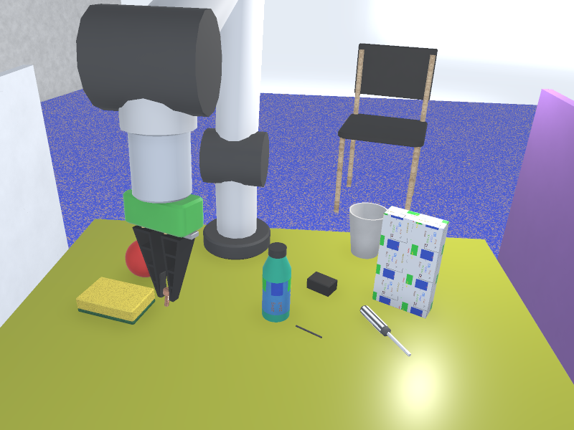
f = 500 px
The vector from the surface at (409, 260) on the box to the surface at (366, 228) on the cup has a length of 0.169 meters.
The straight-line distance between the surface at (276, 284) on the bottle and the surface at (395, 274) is 0.212 meters.
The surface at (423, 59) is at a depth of 2.661 meters.
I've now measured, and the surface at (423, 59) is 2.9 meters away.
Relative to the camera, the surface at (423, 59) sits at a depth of 2.9 meters.
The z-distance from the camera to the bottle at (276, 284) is 0.877 meters.
